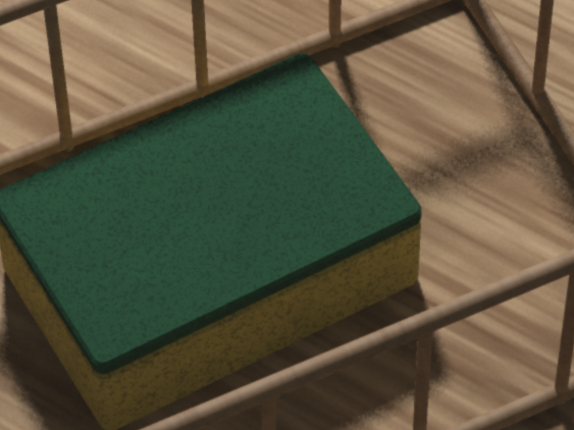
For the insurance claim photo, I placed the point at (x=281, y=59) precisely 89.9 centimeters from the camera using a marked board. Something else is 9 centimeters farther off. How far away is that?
That comes to 98.9 centimeters.
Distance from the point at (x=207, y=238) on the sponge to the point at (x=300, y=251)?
Measured point to point, the point at (x=207, y=238) on the sponge and the point at (x=300, y=251) are 2.8 centimeters apart.
